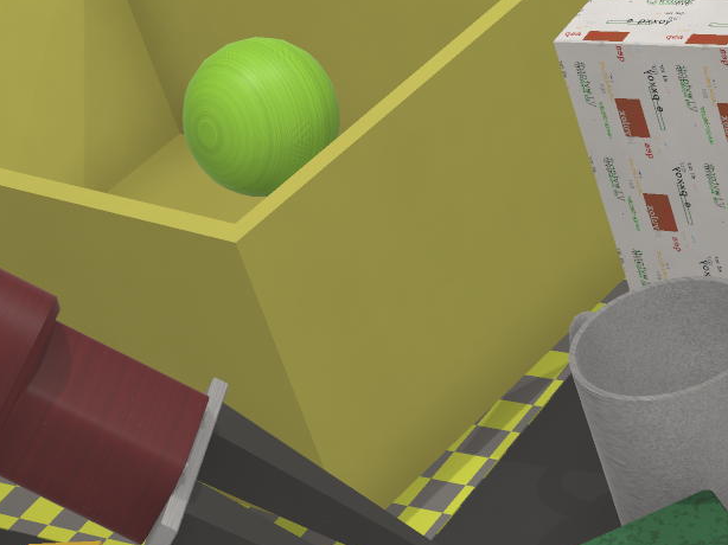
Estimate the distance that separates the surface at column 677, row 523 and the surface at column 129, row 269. 28.3cm
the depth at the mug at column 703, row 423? 115.7cm
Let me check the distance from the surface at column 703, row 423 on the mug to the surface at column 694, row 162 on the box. 14.5cm
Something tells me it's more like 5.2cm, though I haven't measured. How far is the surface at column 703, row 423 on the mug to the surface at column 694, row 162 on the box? 14.5cm
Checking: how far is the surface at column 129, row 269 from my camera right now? 127.1cm
